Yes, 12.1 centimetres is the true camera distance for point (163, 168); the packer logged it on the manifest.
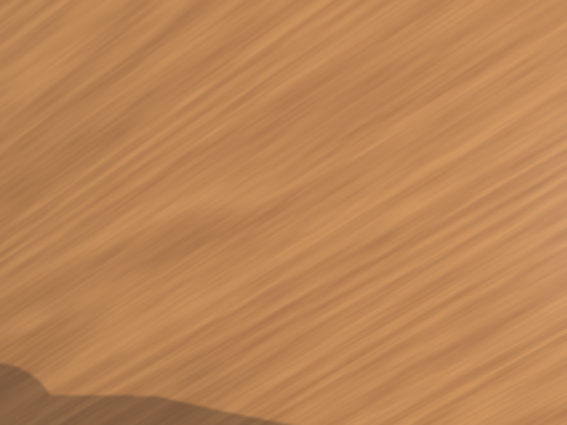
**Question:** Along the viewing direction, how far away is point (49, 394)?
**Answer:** 13.2 centimetres

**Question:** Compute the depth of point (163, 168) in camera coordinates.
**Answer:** 12.1 centimetres

